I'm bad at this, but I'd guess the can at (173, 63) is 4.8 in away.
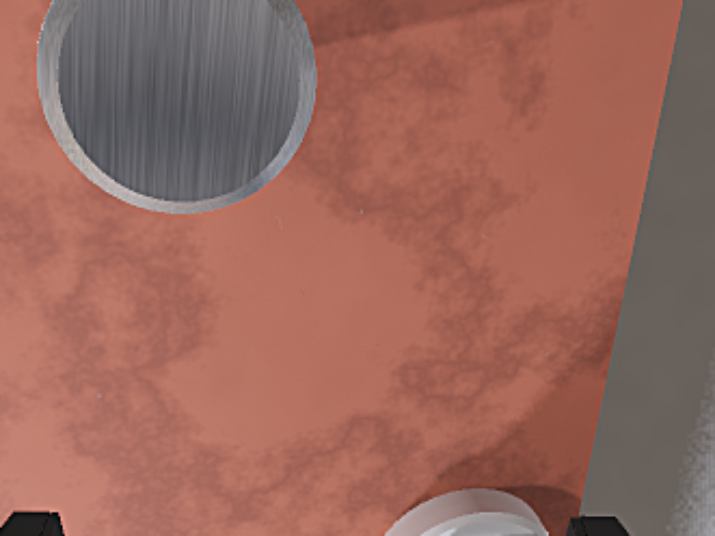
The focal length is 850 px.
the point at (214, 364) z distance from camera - 13.5 in
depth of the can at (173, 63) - 6.3 in
